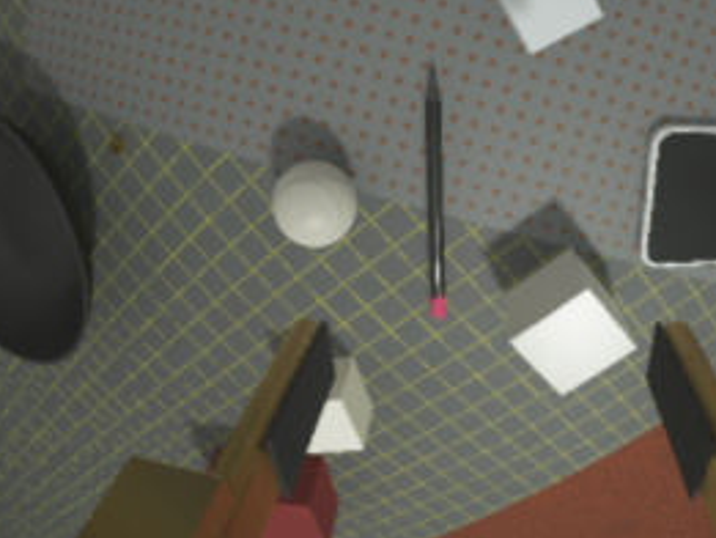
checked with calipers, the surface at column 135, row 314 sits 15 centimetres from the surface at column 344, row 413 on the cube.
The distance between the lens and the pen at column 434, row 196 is 25 centimetres.
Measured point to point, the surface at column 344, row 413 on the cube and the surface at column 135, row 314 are 15 centimetres apart.
